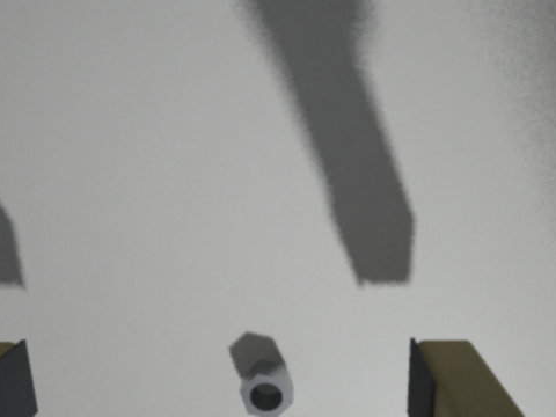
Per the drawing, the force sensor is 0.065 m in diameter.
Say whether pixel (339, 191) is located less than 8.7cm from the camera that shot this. Nope.
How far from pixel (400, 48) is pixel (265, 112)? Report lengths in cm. 3.4
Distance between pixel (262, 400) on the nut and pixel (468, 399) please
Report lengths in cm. 6.2
